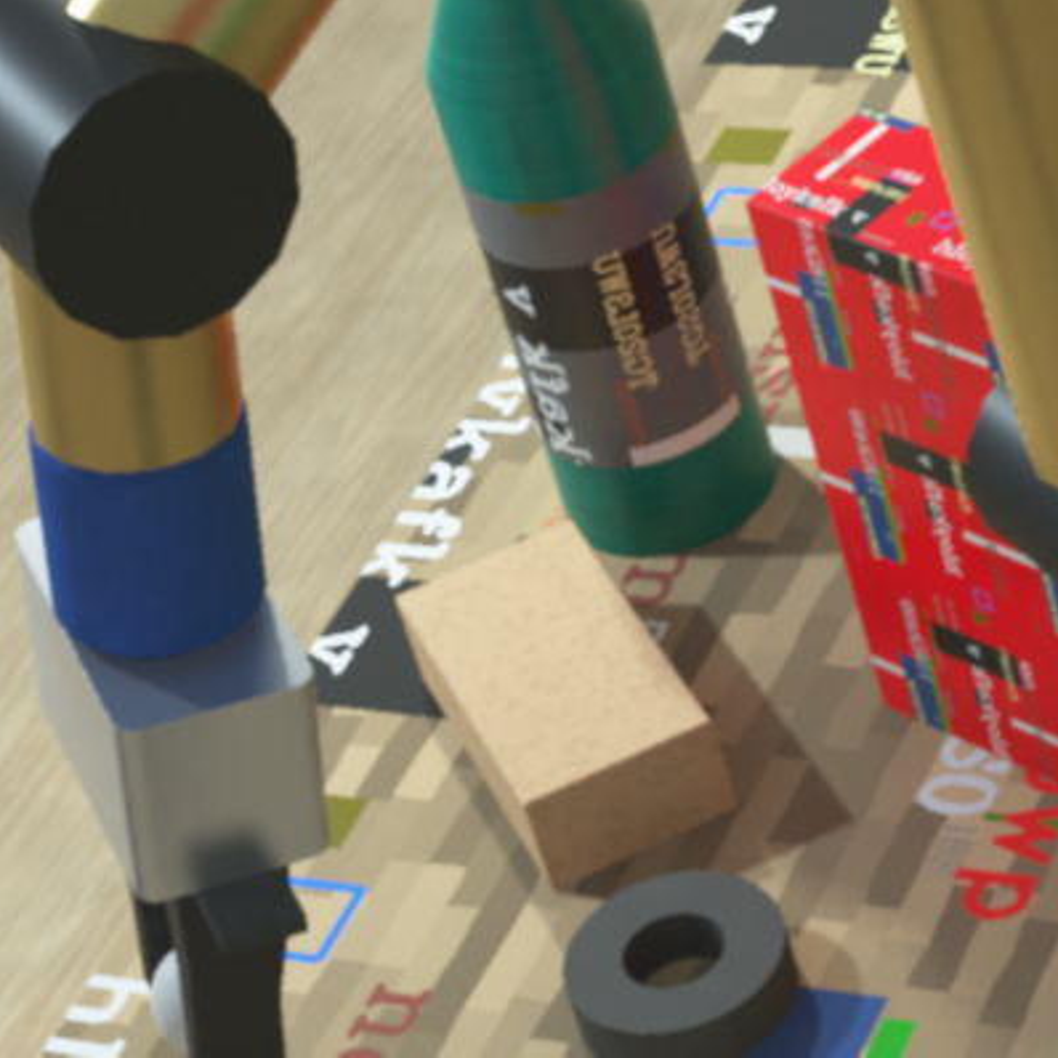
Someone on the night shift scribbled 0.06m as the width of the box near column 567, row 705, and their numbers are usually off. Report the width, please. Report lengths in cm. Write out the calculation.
Depth: about 147.9 cm
Edge pixels: (475, 758), (658, 646)
Size in pixels = sqrt((658 - 475)^2 + (758 - 646)^2) = 215 px
Focal length: about 4640 px
True size = depth * size in pixels / focal length = 147.9 * 215 / 4640 = 6.9 cm
